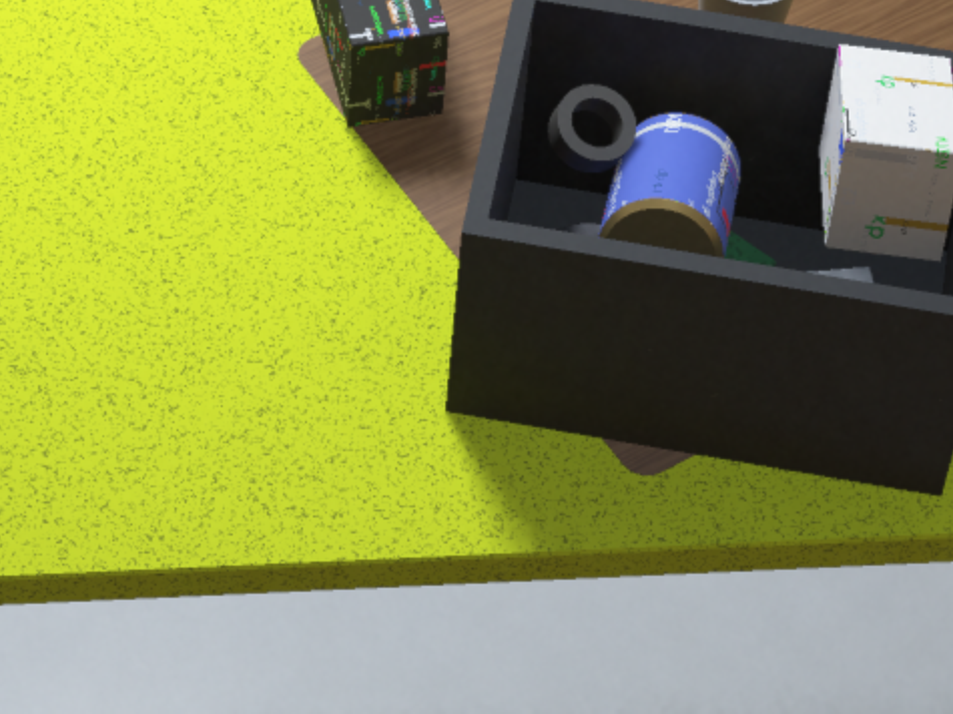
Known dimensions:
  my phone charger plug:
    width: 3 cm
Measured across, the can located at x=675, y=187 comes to 7 cm.
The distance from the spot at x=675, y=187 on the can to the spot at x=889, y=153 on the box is 13 cm.
